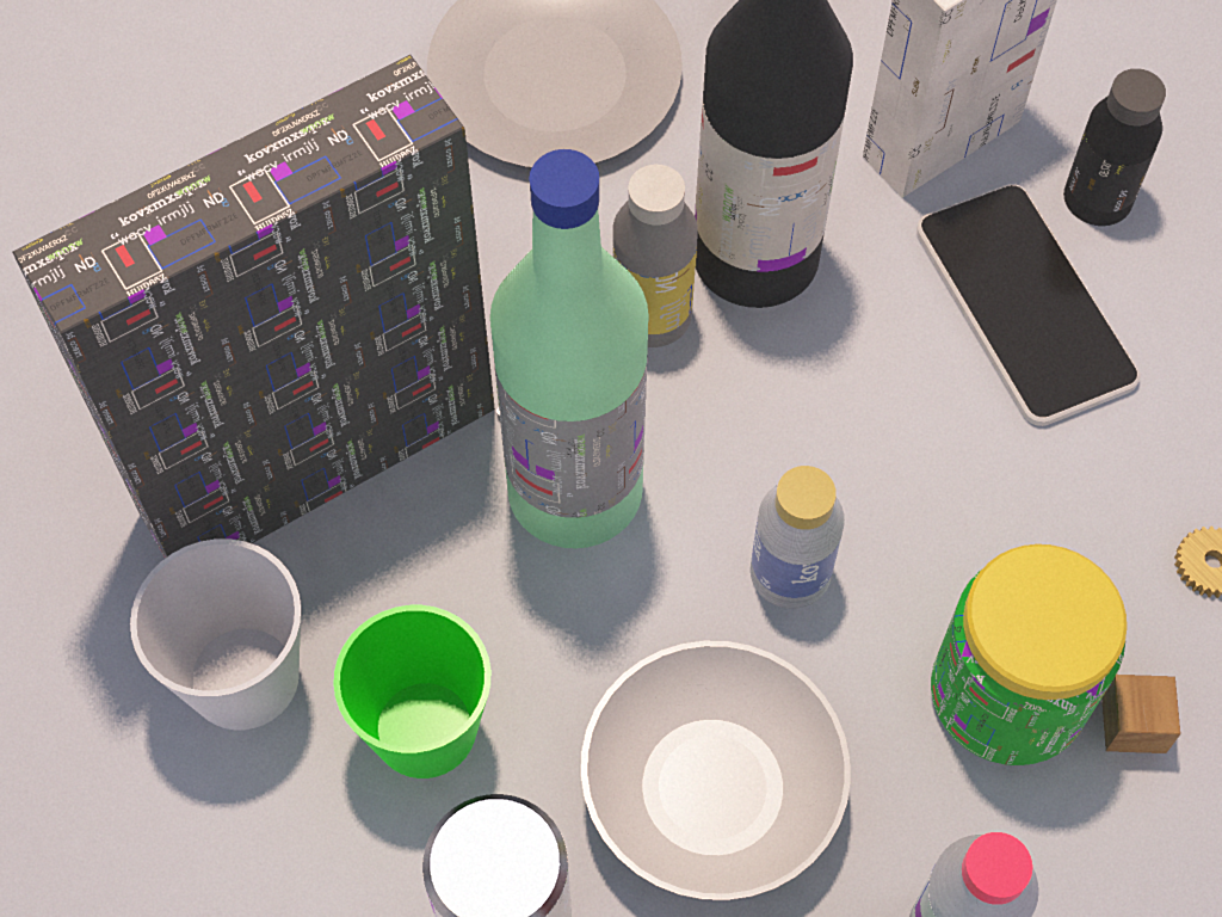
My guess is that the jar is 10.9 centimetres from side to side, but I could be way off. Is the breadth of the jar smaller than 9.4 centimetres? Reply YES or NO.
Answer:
YES
